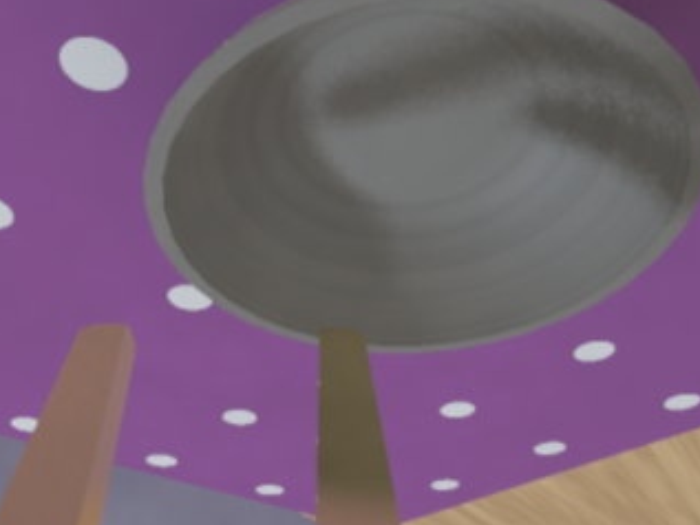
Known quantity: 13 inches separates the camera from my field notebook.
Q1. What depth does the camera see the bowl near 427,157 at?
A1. Roughly 6 inches.

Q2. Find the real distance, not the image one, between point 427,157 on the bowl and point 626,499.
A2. Roughly 10 inches.

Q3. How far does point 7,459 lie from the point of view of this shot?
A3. Roughly 23 inches.

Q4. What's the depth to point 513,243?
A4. Roughly 6 inches.

